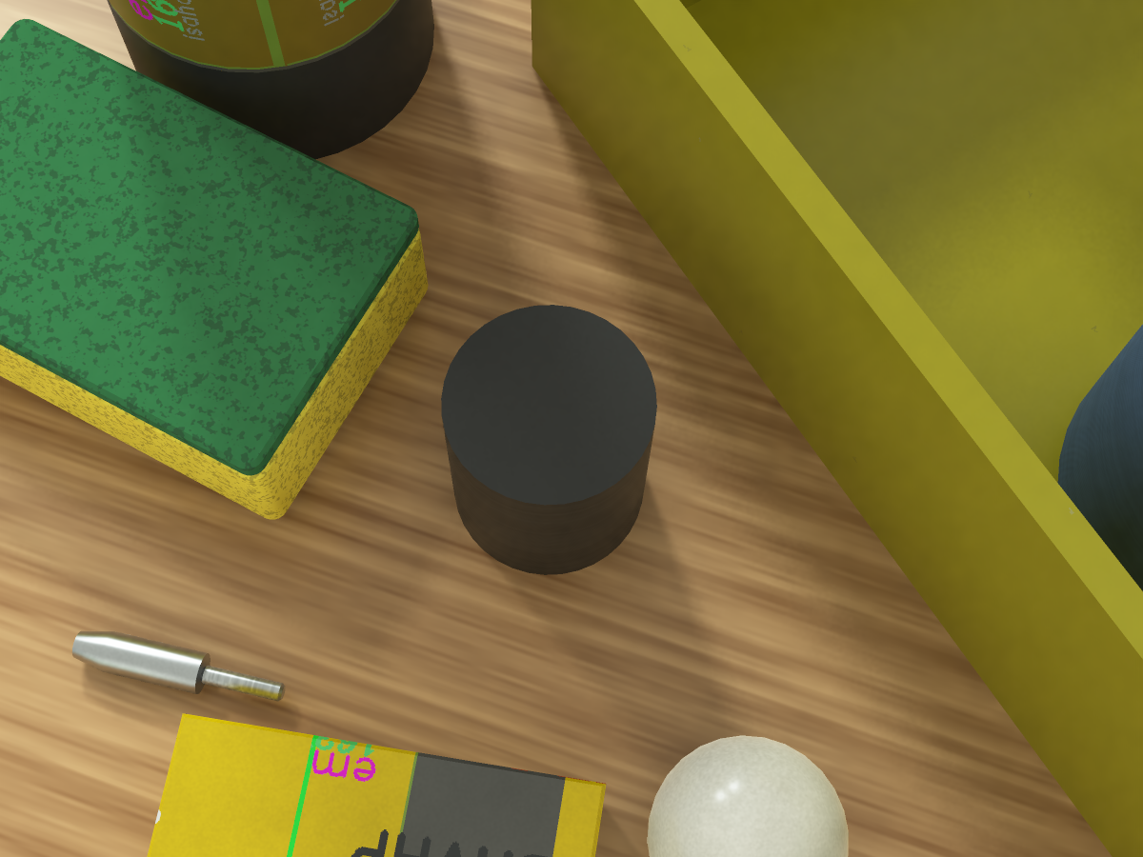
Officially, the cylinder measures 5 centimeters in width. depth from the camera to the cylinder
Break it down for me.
True size = 5.0 cm (from the question)
Edges: (443, 422), (648, 456)
Apparent size = sqrt((648 - 443)^2 + (456 - 422)^2) = 208 px
Focal length: about 1650 px
Distance from the camera = focal length * true size / apparent size = 1650 * 5.0 / 208 = 39.7 cm
